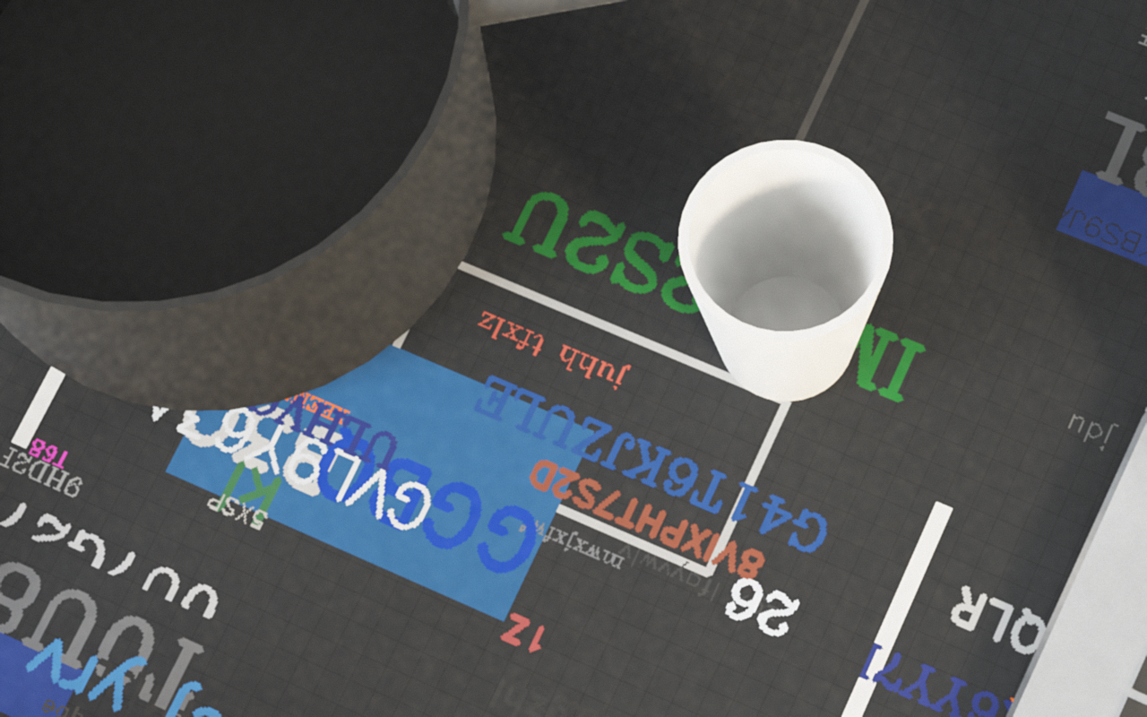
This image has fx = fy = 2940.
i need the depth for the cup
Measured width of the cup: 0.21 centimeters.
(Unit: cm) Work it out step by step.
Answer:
0.21 centimeters can't be right, so I'll go by the picture.
True span: about 6.4 cm
Endpoints: (680, 223), (872, 305)
Span in pixels = sqrt((872 - 680)^2 + (305 - 223)^2) = 209 px
Distance = focal length * true span / span in pixels = 2940 * 6.4 / 209 = 90.0 cm
